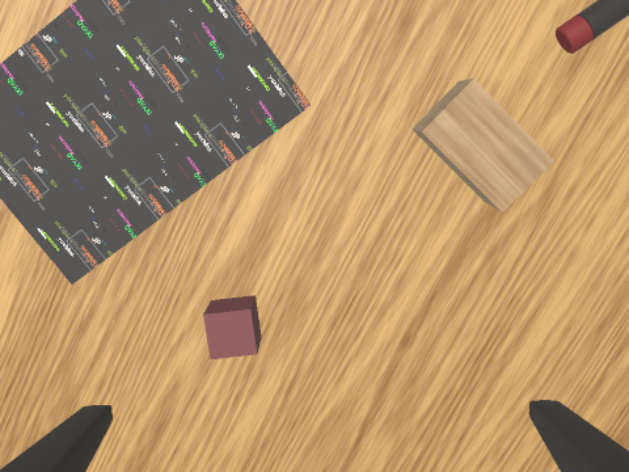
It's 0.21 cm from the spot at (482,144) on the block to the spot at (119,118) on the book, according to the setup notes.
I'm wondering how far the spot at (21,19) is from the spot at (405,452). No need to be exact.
Around 0.37 m.

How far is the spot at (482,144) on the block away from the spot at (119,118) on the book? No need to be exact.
Roughly 0.21 m. The 0.21 cm figure must have the wrong number or unit.

